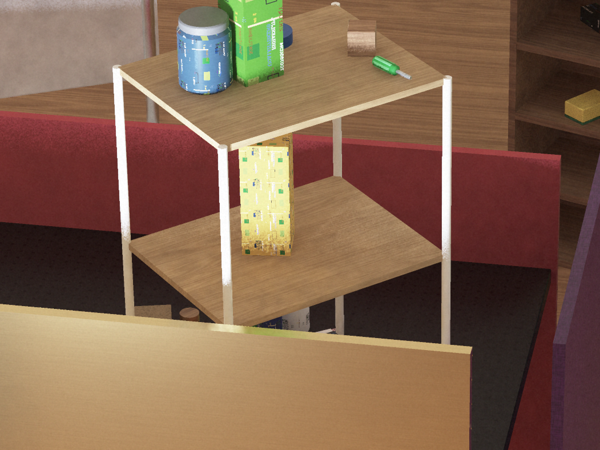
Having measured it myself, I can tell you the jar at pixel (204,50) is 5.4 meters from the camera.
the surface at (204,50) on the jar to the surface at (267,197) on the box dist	0.35 meters
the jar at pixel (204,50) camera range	5.4 meters
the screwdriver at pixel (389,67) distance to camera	5.5 meters
